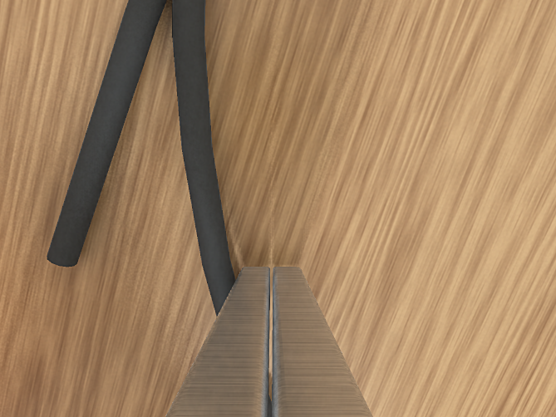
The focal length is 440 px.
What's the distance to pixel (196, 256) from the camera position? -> roughly 0.109m
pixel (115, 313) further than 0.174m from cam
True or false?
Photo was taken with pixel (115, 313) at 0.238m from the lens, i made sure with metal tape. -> true
